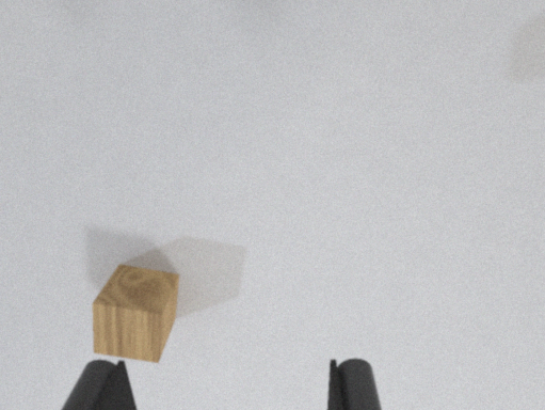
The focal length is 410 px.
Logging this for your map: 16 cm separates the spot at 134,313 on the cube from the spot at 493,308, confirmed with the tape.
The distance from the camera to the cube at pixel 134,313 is 16.4 cm.
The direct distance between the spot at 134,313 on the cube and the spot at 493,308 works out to 16 cm.
